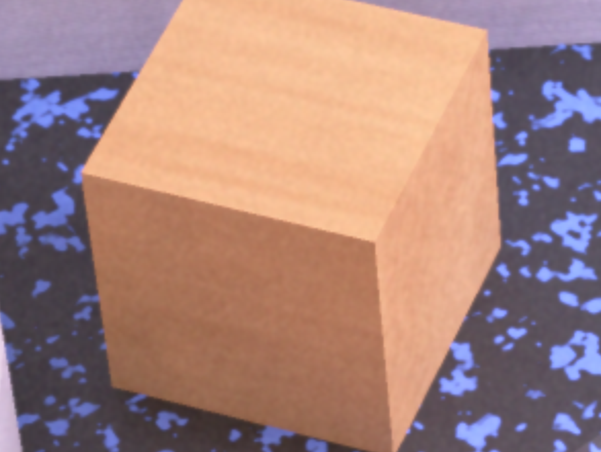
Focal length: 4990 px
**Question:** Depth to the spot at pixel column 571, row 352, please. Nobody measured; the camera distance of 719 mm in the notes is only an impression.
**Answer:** About 728 mm.

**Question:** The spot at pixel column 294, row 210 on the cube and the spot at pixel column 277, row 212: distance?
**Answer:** About 2 mm.

